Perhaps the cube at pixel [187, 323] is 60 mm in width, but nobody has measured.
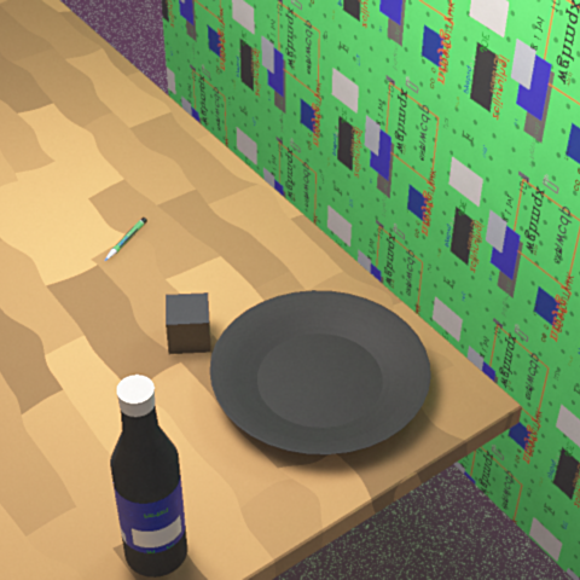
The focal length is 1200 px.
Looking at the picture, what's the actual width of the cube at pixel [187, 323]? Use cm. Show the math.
Distance: about 129.2 cm
Opposite edges: (165, 324), (209, 322)
Size in the image = sqrt((209 - 165)^2 + (324 - 322)^2) = 44 px
True size = distance * size in the image / focal length = 129.2 * 44 / 1200 = 4.7 cm
